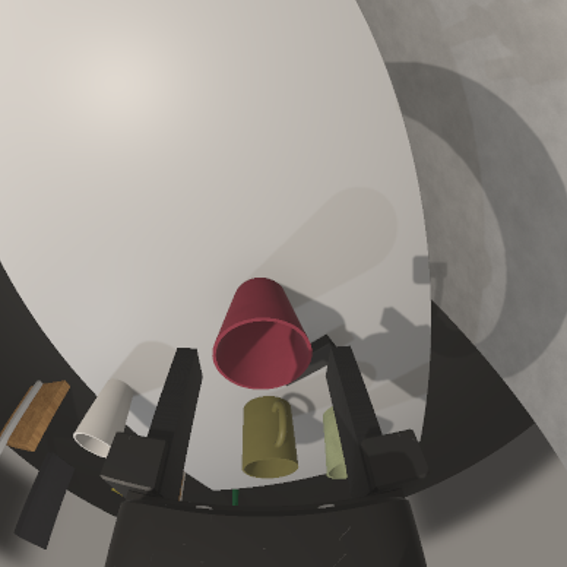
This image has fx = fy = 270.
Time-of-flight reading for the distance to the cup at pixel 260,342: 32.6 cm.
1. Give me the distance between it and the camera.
32.6 cm.
